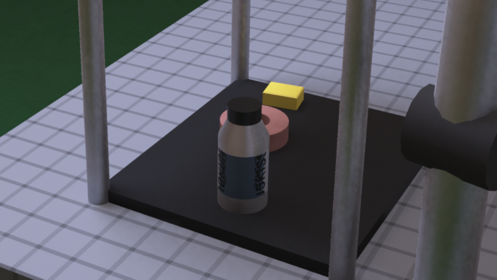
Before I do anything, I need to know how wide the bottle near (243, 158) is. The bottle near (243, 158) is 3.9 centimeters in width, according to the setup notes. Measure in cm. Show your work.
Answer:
Actual span ≈ 3.9 cm (as stated)
So the width is 3.9 cm.
